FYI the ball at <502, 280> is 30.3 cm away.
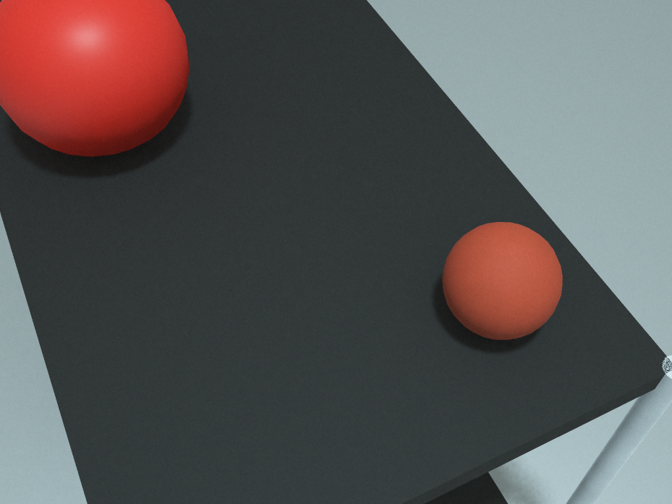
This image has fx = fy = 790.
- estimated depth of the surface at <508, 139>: 79.9 cm
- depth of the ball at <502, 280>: 30.3 cm
